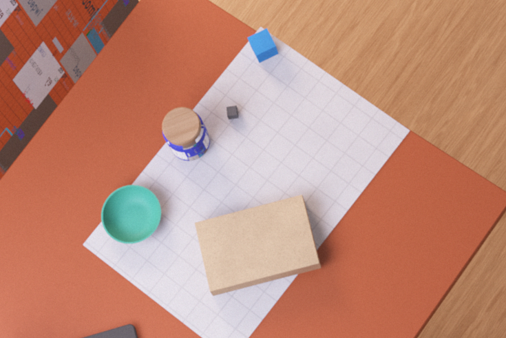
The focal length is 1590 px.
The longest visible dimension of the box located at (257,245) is 0.6 ft.
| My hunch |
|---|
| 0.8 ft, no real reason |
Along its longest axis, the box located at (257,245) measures 0.6 ft.
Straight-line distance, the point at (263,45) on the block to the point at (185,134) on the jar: 0.8 ft.
